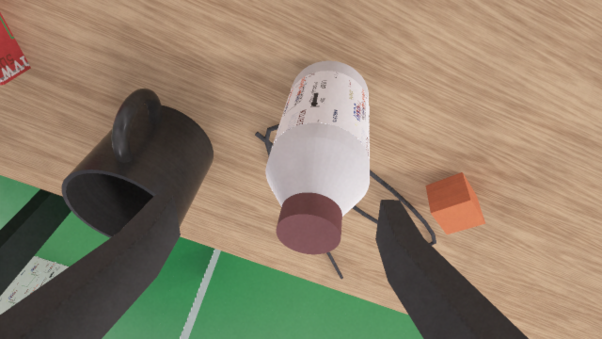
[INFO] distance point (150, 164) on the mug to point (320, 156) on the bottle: 130 mm
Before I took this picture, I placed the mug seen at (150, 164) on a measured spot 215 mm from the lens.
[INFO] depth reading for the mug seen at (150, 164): 215 mm
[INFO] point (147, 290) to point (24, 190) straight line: 969 mm
